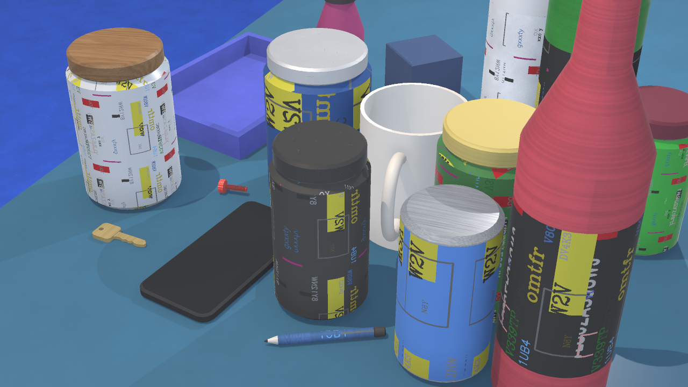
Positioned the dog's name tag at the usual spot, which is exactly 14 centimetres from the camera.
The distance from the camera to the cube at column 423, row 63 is 92 centimetres.
